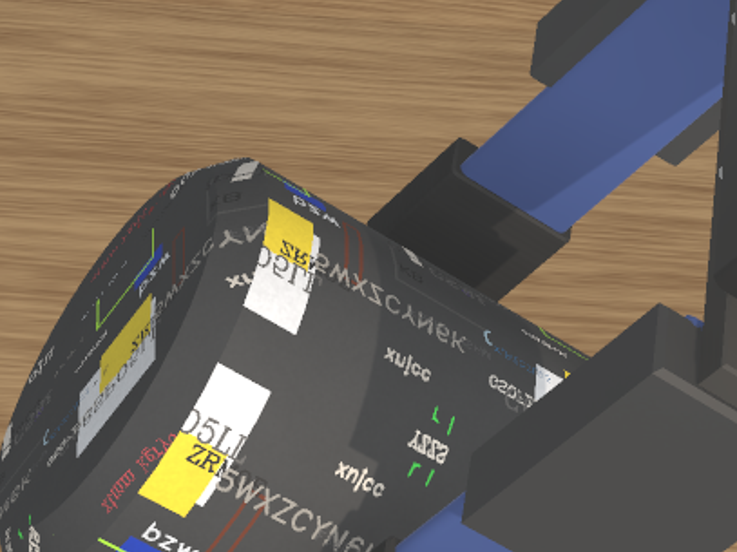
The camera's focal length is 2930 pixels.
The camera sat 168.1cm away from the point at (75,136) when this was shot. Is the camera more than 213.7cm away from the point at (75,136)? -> no
